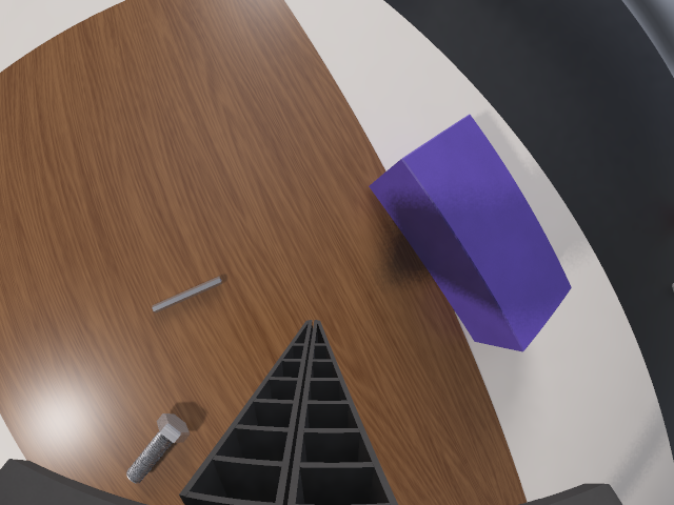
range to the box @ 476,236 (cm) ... 18.5
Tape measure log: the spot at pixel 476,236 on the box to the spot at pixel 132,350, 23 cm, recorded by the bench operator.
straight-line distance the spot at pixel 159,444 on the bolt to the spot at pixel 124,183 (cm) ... 17.5
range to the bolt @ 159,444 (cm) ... 17.4
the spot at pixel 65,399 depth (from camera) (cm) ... 17.3
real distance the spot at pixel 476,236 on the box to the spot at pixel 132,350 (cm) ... 23
